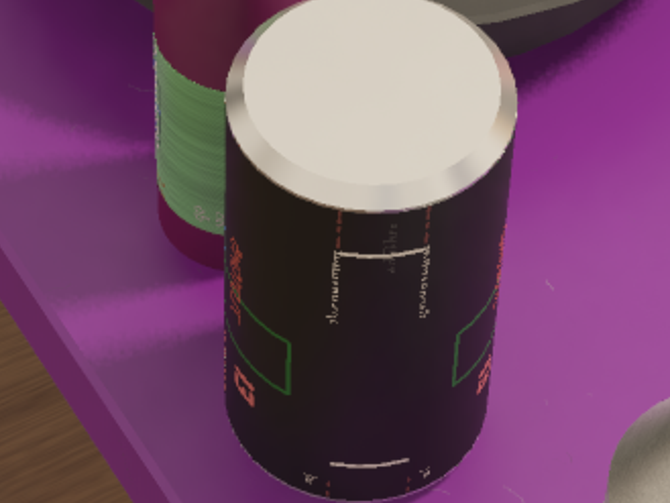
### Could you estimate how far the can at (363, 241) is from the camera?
Close to 0.756 meters.

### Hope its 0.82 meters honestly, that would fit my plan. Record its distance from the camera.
0.756 meters from the camera.

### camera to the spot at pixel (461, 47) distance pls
0.772 meters from the camera.

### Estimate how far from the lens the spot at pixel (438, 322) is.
About 0.787 meters.

